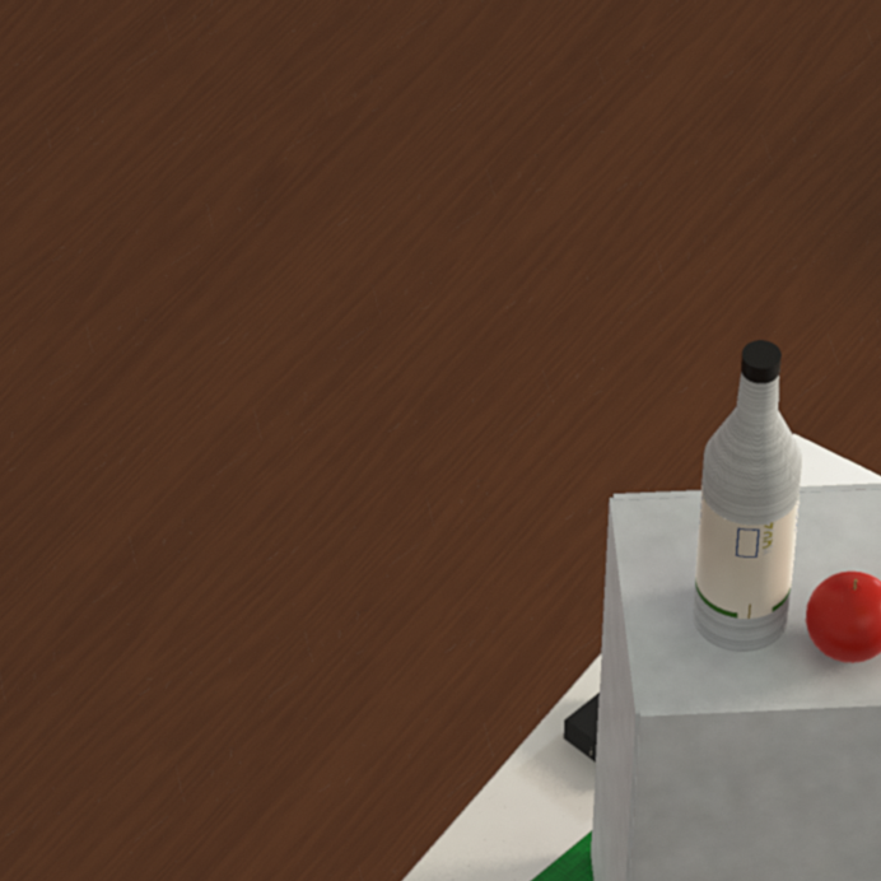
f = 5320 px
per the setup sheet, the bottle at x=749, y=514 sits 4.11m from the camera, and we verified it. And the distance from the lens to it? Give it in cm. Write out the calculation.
Distance from the camera ≈ 411.0 cm (as stated)
Answer: 411.0 cm
